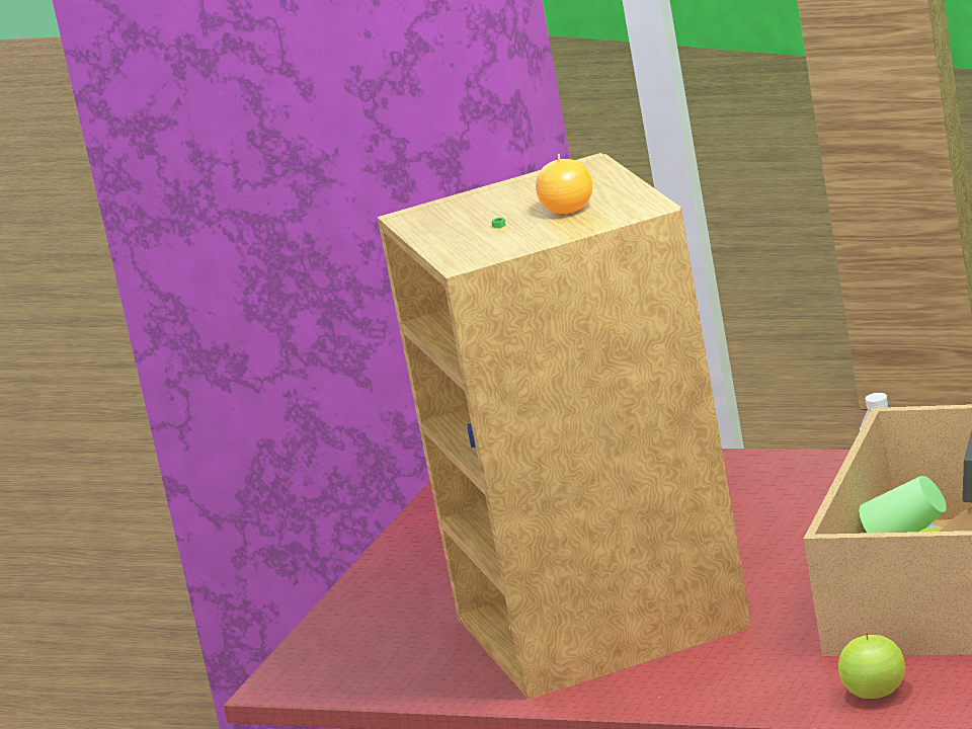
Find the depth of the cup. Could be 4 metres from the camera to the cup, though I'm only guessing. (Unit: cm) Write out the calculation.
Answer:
Physical size ≈ 11.1 cm
Edge pixels: (866, 529), (941, 493)
Apparent size = √((941 - 866)² + (529 - 493)²) = 83 px
Focal length ≈ 3770 px
Distance from the camera = focal length × physical size / apparent size = 3770 × 11.1 / 83 = 504.2 cm
